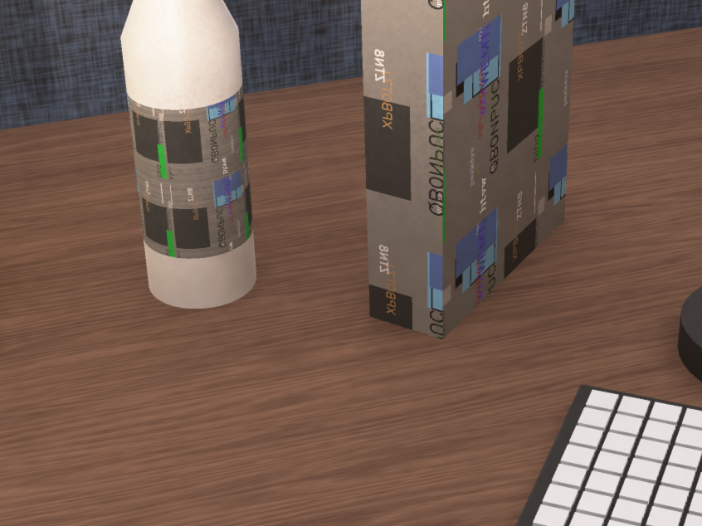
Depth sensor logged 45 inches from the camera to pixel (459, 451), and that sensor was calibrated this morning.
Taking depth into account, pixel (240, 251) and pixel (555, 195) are 12 inches apart.
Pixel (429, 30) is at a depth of 45 inches.
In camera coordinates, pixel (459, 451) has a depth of 45 inches.
